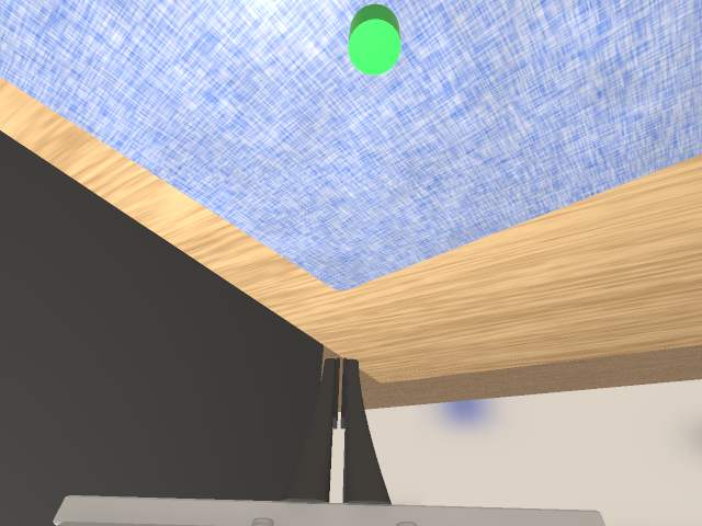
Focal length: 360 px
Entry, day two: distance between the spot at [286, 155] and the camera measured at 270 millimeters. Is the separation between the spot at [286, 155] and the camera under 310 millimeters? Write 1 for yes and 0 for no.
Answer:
1
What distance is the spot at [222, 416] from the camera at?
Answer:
It's 559 millimeters away.
